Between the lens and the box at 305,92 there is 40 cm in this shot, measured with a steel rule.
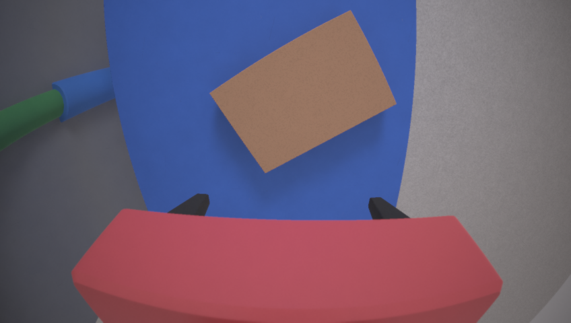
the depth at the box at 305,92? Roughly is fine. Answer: 40 cm
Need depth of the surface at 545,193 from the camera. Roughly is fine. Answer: 142 cm
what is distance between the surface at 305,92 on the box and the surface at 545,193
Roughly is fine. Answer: 256 cm
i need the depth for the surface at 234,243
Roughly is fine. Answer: 8 cm
